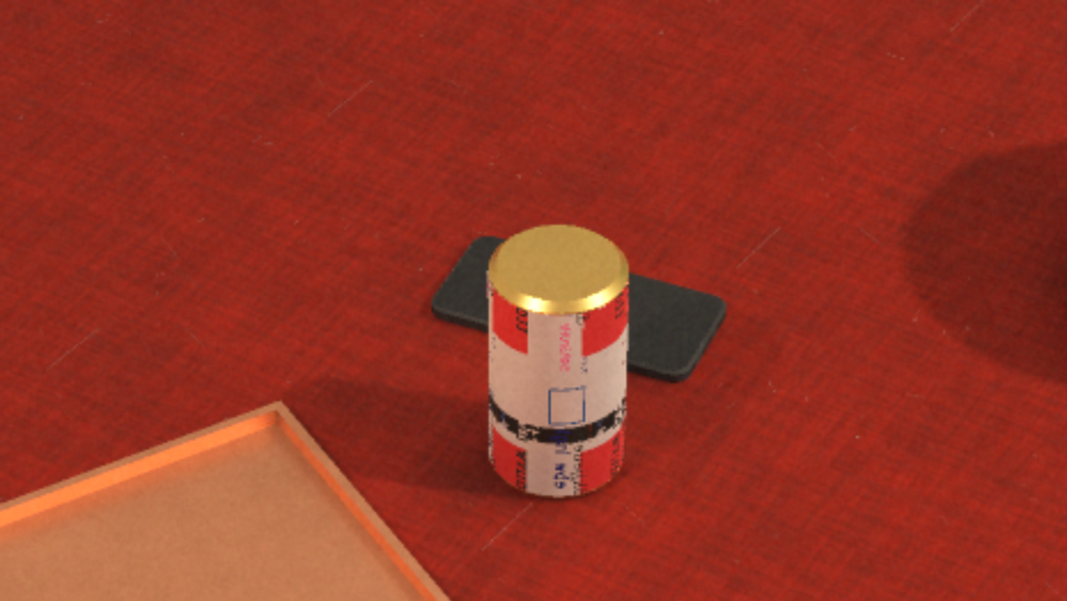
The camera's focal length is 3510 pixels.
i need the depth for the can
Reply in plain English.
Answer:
It's about 5.4 ft away.
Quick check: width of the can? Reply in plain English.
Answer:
Probably around 0.2 ft.
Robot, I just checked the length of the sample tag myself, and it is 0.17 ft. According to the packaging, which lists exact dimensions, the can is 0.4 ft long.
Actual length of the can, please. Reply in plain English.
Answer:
0.4 ft, as you mentioned.
